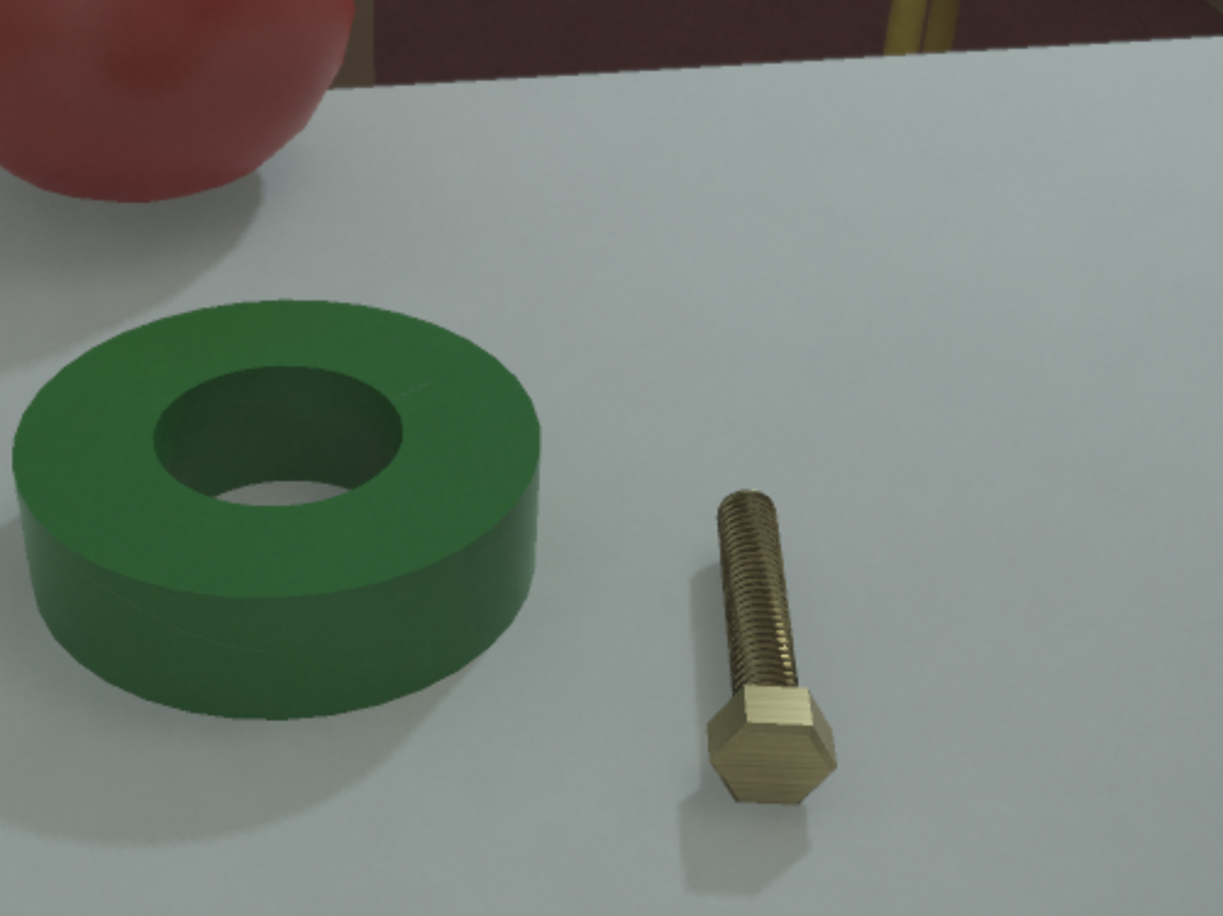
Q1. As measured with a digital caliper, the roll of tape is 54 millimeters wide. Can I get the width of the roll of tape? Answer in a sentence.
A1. The stated value is 54 millimeters.

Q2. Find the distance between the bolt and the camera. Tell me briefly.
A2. 178 millimeters.

